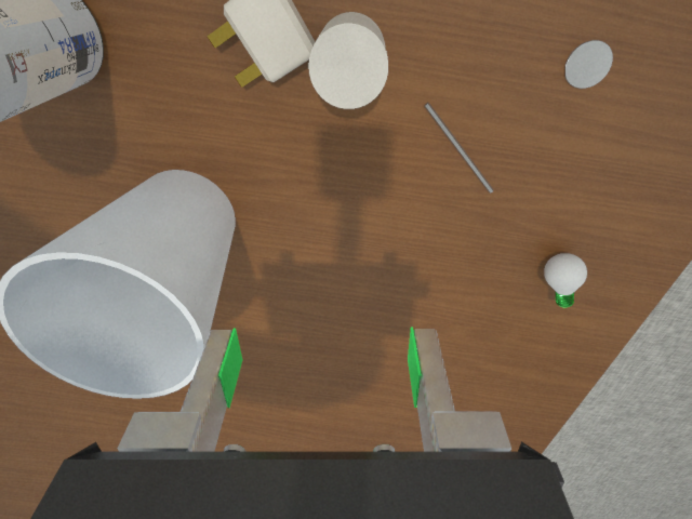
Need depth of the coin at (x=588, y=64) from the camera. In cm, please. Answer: I'd estimate 22.5 cm.
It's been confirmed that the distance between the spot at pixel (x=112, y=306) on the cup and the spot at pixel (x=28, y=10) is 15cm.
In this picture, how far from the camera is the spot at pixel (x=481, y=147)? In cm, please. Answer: 25.5 cm from the camera.
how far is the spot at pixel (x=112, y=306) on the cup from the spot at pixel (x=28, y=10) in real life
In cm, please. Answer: 15 cm
